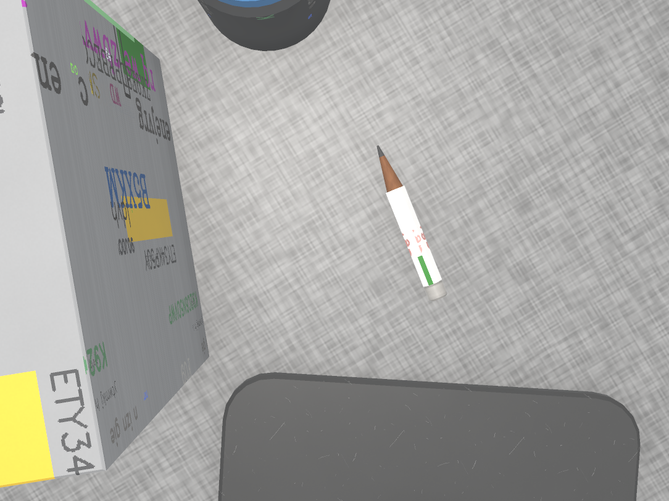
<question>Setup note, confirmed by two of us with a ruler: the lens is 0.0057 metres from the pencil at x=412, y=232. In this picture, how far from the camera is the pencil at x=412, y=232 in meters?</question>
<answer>Roughly 0.465 metres. The 0.0057 metres figure must have the wrong number or unit.</answer>
